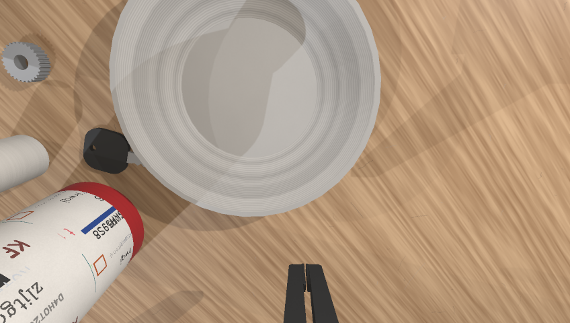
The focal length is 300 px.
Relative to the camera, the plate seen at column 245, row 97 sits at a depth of 177 mm.
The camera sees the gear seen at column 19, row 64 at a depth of 174 mm.
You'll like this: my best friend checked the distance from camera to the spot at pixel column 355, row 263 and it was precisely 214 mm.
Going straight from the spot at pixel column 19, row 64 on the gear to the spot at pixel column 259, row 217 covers 168 mm.
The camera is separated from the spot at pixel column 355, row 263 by 214 mm.
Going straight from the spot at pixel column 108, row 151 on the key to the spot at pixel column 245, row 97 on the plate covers 94 mm.
